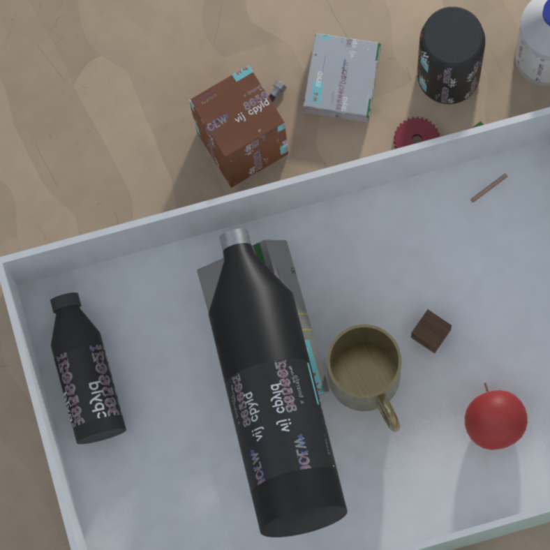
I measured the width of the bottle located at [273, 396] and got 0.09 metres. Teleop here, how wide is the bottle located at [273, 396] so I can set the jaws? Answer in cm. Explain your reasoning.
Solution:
Actual size = 9.0 cm, as given
No estimate is needed, so the answer is 9.0 cm.
